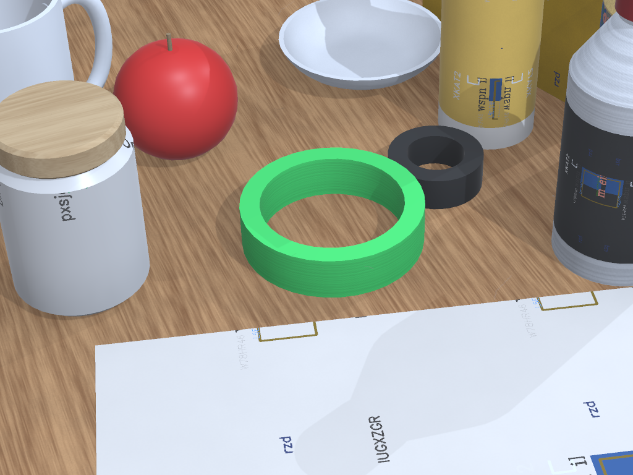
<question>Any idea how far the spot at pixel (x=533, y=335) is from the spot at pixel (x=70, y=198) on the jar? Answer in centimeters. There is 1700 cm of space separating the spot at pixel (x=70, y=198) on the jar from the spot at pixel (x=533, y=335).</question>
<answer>That 1700 cm doesn't fit this picture. I'd estimate 23.2 cm.</answer>
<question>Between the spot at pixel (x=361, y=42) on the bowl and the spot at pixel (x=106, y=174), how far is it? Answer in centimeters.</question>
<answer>28.5 cm.</answer>
